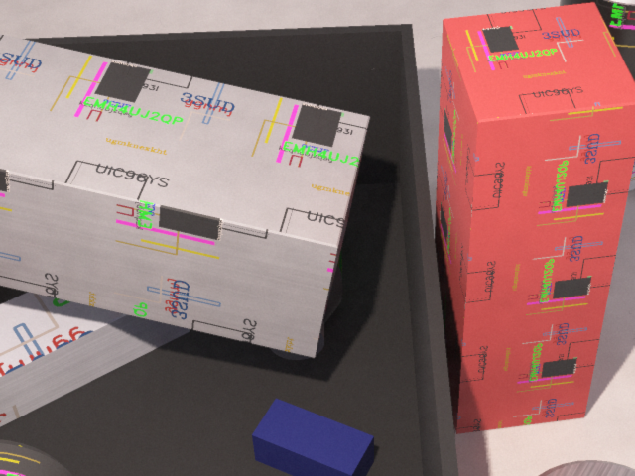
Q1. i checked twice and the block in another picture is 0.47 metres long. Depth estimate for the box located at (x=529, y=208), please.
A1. 0.517 metres

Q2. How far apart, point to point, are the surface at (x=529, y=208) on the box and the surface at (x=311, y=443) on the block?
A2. 0.17 metres

